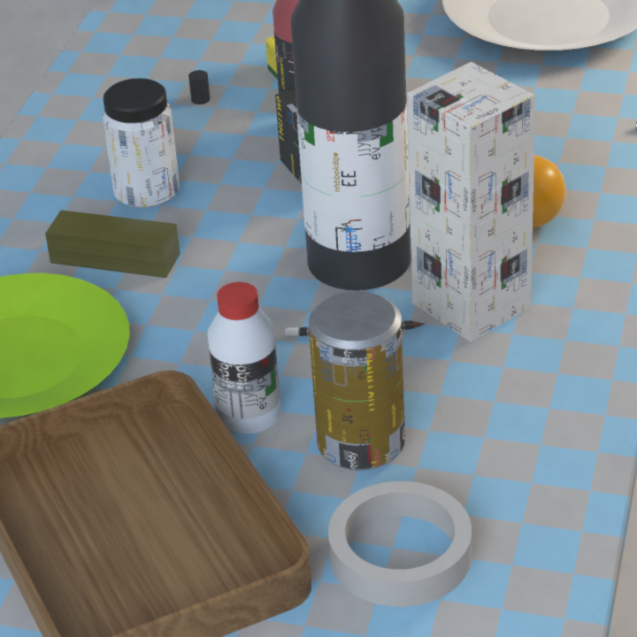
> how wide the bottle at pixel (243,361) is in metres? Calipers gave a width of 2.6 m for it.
2.6 m can't be right. It looks like about 0.05 m.
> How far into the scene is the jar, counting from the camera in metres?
Roughly 1.61 m.
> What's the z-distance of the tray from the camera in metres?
Roughly 1.34 m.
